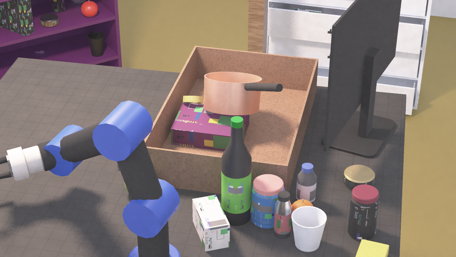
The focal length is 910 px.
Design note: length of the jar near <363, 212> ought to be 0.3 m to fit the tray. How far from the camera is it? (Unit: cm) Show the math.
Physical span: about 14.2 cm
Edges: (361, 240), (366, 184)
Apparent span = sqrt((366 - 361)^2 + (240 - 184)^2) = 56 px
Depth = focal length * physical span / apparent span = 910 * 14.2 / 56 = 230.8 cm
